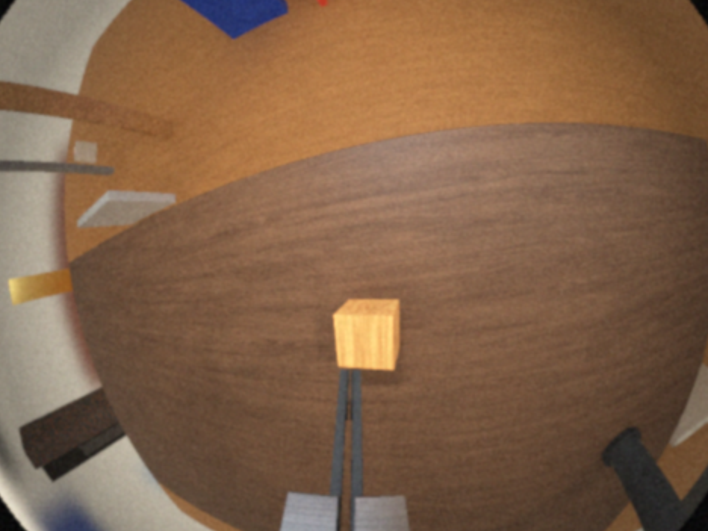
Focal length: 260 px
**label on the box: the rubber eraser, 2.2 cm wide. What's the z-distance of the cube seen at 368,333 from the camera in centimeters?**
Approximately 24.8 cm.

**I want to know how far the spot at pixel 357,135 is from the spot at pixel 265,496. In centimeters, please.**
Approximately 127.3 cm.

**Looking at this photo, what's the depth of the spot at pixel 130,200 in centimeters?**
Approximately 101.4 cm.

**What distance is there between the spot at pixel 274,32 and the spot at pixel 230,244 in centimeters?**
Approximately 147 cm.

